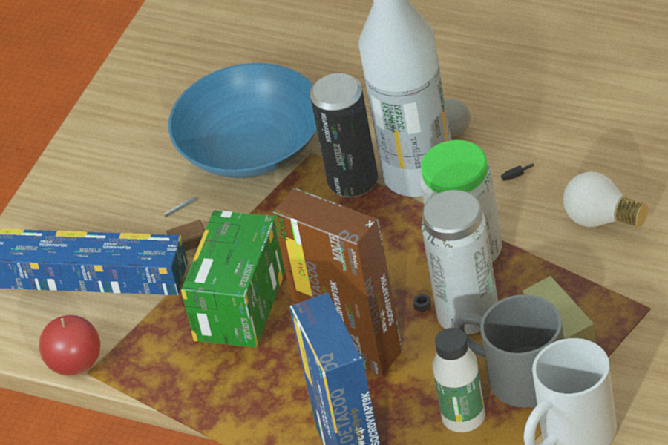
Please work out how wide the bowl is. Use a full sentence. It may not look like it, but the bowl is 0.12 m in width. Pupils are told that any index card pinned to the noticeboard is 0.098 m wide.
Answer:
The bowl has a width of 0.12 m.
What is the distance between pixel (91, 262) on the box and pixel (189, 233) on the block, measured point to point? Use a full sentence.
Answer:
The vector from pixel (91, 262) on the box to pixel (189, 233) on the block has a length of 0.09 m.
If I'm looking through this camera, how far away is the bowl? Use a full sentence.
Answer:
The bowl has a depth from the camera of 2.75 m.
